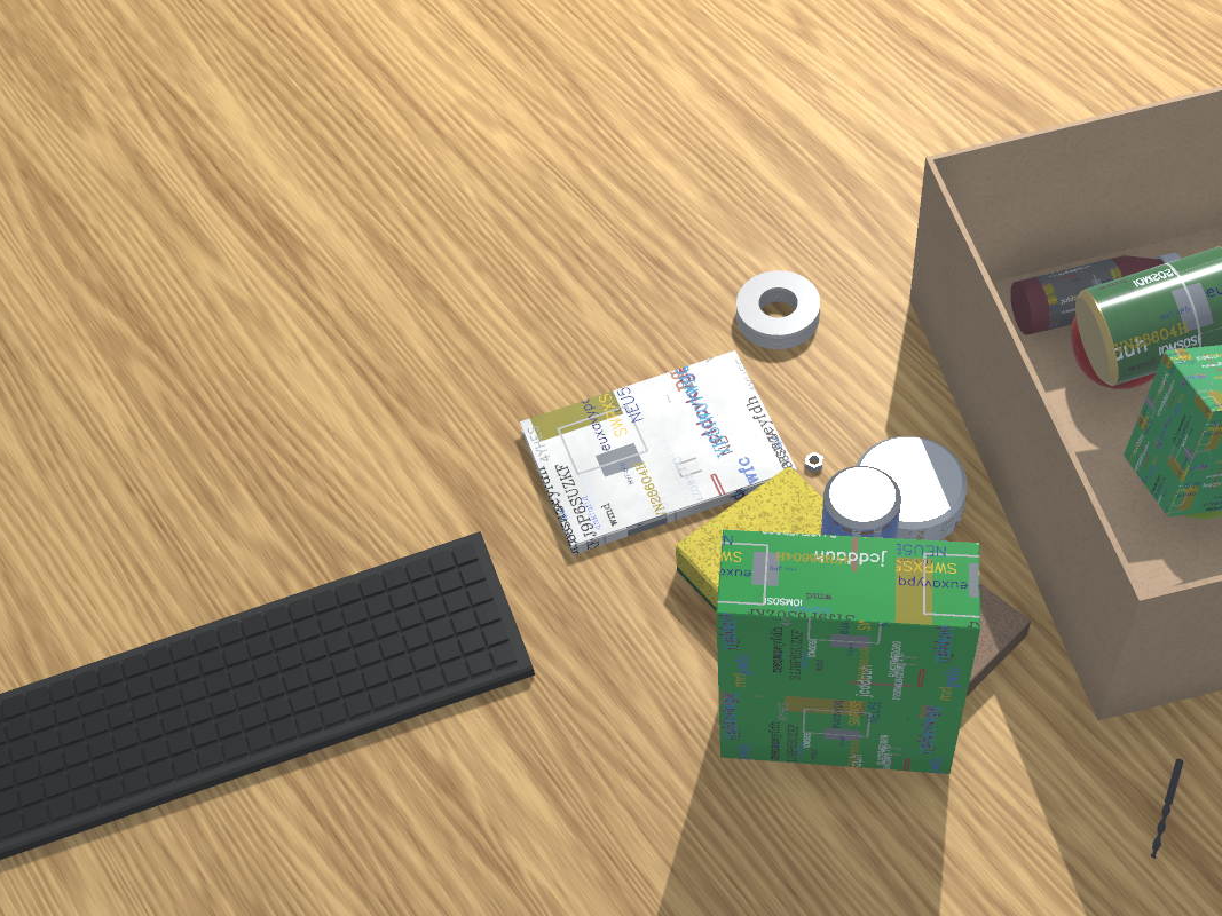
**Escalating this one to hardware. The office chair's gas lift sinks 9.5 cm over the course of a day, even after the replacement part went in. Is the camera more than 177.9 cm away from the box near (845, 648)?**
no

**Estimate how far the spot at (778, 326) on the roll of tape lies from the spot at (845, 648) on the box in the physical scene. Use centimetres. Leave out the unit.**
41.4

